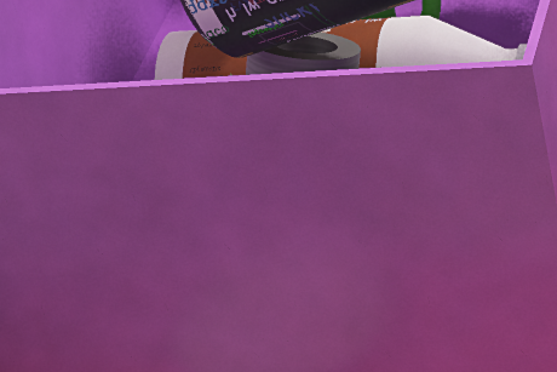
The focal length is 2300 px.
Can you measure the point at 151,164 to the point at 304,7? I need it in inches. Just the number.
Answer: 4.7
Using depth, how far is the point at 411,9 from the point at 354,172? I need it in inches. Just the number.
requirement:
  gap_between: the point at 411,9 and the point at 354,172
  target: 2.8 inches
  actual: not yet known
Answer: 14.4
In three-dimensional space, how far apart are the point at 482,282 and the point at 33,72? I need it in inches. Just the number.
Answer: 12.2
